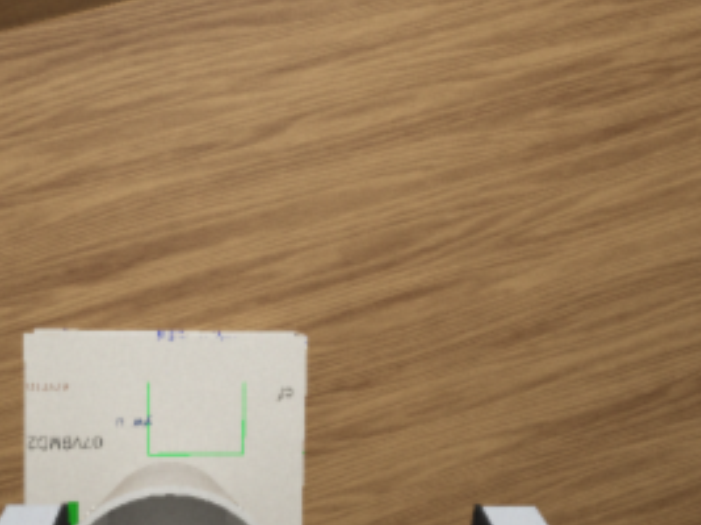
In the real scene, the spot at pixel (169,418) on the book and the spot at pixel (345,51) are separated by 0.205 m, point to point.
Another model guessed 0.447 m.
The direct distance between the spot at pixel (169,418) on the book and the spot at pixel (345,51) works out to 0.205 m.
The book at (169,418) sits 0.29 m from the camera.
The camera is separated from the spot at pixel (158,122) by 0.315 m.
